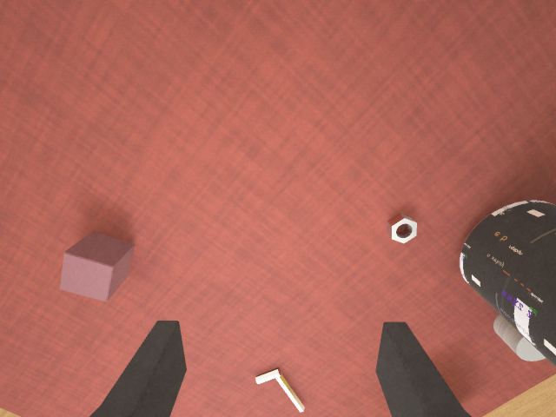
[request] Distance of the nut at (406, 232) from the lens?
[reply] 18.4 cm
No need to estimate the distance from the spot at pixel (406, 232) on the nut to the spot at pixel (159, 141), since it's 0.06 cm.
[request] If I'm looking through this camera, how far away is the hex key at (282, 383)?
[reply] 23.3 cm
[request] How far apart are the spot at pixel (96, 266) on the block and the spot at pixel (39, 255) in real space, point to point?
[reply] 6.5 cm
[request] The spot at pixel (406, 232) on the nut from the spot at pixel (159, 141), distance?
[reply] 0.06 cm can't be right. It looks like about 16.7 cm.
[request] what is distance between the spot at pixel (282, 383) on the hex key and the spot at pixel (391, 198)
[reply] 17.7 cm
